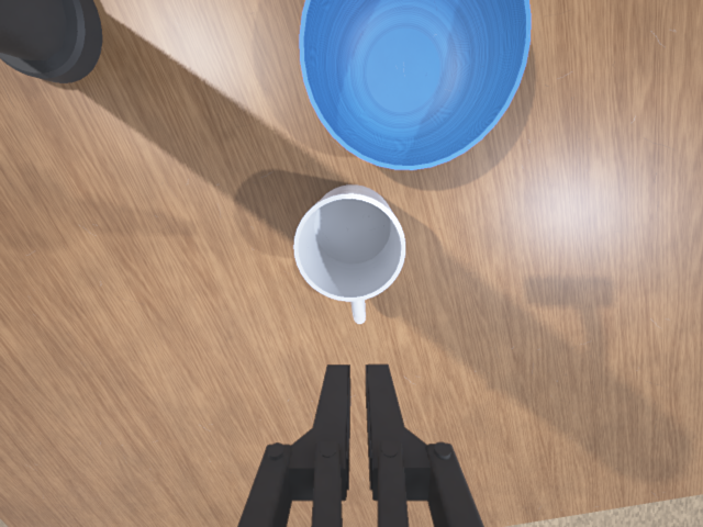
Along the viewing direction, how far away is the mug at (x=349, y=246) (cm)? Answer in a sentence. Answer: The depth of the mug at (x=349, y=246) is 30 cm.
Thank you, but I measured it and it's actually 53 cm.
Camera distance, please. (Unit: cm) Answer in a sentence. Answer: The z-distance from the camera to the mug at (x=349, y=246) is 53 cm.
